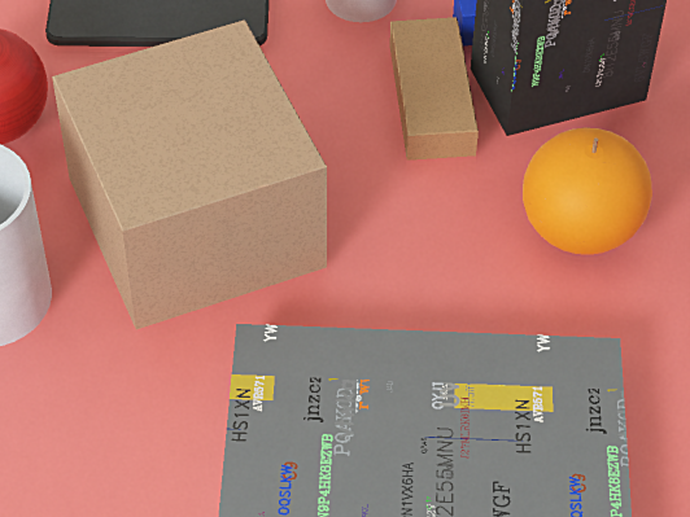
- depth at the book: 0.97 m
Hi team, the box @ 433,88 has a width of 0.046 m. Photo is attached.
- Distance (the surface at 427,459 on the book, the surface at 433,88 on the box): 0.277 m
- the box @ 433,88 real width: 0.046 m
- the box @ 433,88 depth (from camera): 1.144 m
